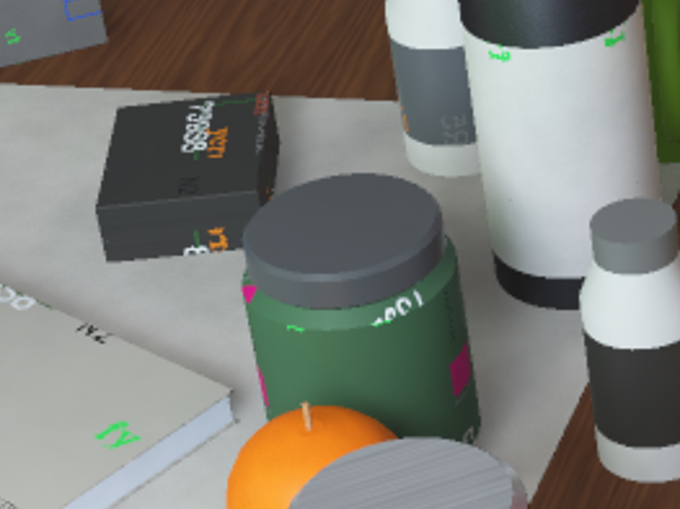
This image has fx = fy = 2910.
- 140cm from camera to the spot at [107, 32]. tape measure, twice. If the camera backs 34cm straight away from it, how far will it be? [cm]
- 174cm
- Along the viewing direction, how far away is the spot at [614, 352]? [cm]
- About 100.8cm
